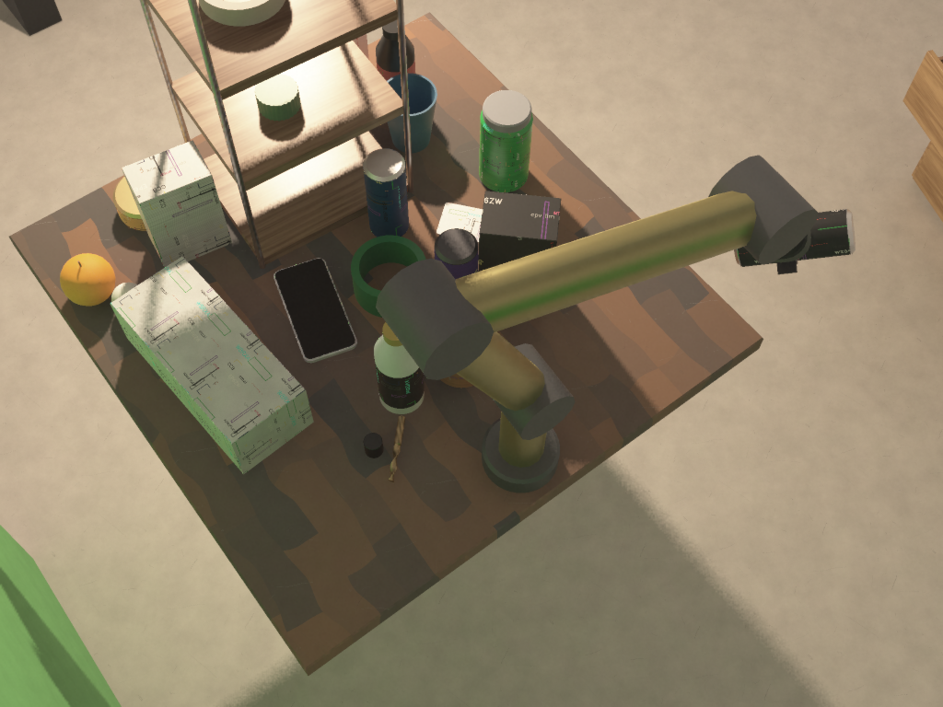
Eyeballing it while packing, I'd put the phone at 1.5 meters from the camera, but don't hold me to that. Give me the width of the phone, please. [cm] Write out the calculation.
Depth ≈ 145.6 cm
Edges: (289, 319), (340, 300)
Apparent span = √((340 − 289)² + (319 − 300)²) = 54 px
Focal length ≈ 1130 px
True span = depth × apparent span ÷ focal length = 145.6 × 54 ÷ 1130 = 7.0 cm
